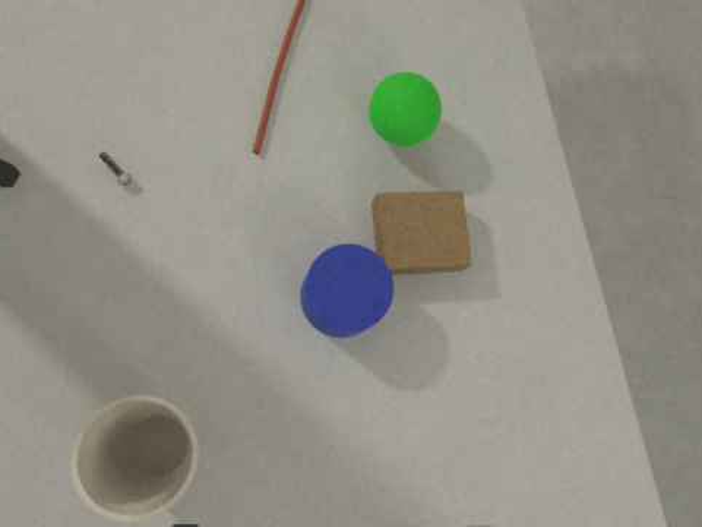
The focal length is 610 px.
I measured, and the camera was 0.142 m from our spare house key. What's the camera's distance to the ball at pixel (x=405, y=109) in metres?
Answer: Around 0.45 m.
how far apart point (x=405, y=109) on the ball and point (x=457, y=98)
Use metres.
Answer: Around 0.09 m.
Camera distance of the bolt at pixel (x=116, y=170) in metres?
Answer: Around 0.45 m.
